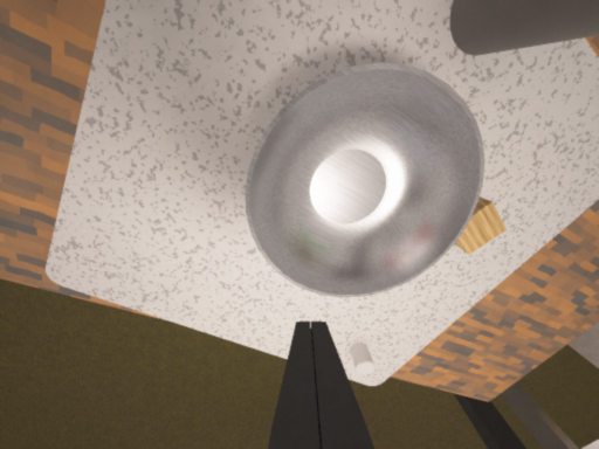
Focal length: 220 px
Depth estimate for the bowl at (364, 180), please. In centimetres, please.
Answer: Close to 20.7 centimeters.
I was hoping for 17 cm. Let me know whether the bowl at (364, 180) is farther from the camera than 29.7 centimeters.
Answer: no
